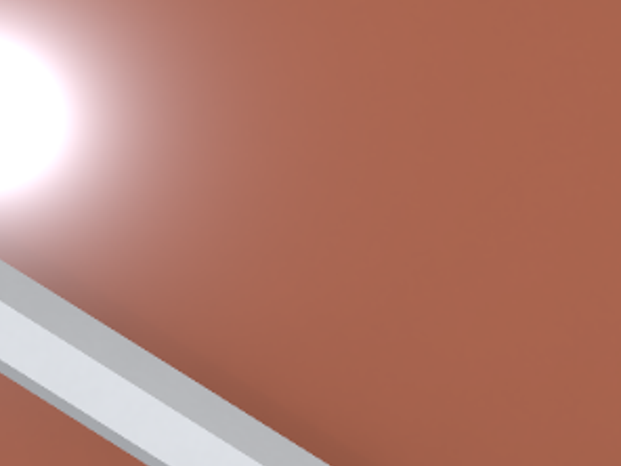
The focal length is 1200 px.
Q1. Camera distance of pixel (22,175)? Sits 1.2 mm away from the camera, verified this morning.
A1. About 114 mm, going by the photo. Is 1.2 mm a typo?

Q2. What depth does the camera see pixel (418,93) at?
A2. 107 mm.

